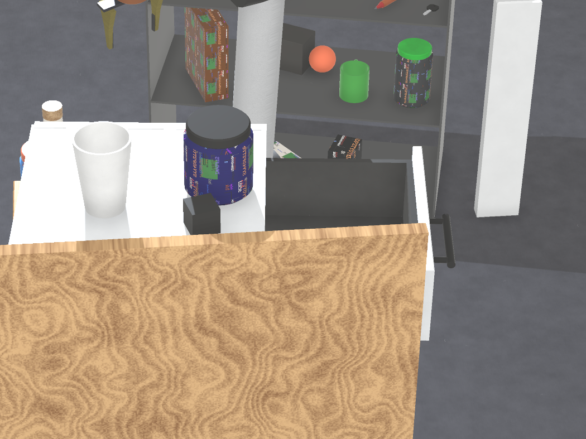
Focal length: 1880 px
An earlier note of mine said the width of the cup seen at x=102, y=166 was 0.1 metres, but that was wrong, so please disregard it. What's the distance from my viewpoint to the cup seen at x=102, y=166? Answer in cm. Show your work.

Actual span ≈ 6.3 cm
Opposite edges: (77, 169), (128, 169)
Span in the image = 128 − 77 = 51 px
Distance = focal length × actual span ÷ span in the image = 1880 × 6.3 ÷ 51 = 232.2 cm
